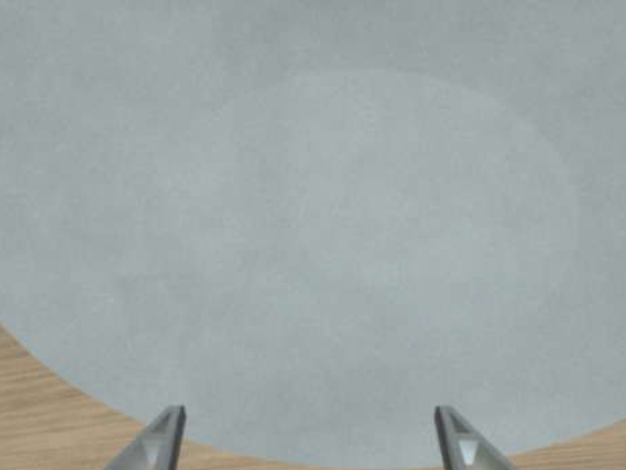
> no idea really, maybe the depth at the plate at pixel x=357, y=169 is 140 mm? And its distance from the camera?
160 mm
